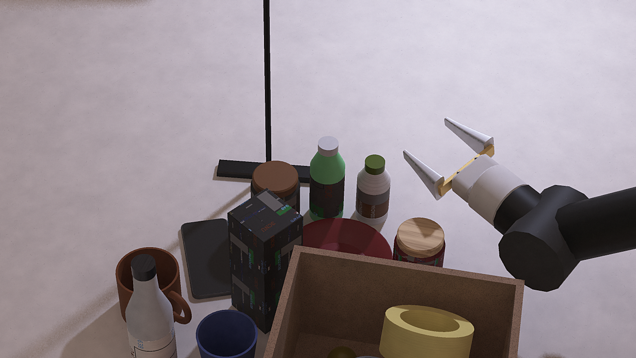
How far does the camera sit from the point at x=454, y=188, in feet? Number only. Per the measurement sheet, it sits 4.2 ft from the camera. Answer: 4.2
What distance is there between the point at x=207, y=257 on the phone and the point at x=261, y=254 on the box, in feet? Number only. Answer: 0.5
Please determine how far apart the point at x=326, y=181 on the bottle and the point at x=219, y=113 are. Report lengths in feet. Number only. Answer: 0.8
